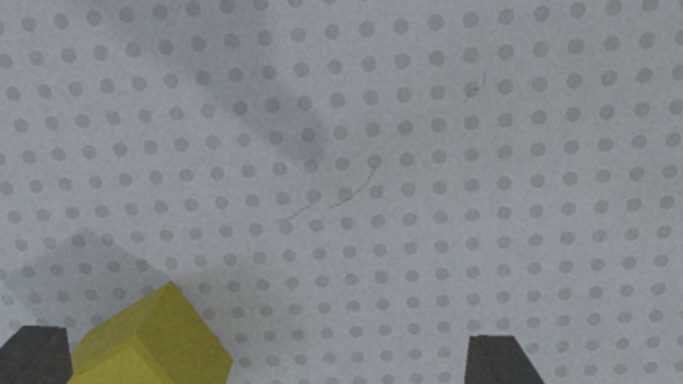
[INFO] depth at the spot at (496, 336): 10.2 cm
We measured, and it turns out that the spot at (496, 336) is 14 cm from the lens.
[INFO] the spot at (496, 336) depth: 14 cm
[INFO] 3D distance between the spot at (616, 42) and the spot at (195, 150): 15.5 cm
